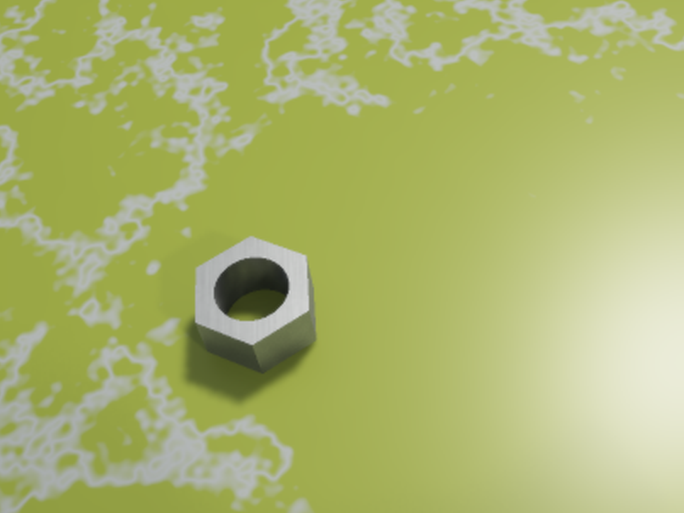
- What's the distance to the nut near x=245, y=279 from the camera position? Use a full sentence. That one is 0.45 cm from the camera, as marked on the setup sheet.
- About 14.4 cm, going by the photo. Is 0.45 cm a typo?
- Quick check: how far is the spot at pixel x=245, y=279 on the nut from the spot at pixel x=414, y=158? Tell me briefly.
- I get 3.6 cm.
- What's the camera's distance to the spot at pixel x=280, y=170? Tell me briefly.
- The camera is 16 cm from the spot at pixel x=280, y=170.
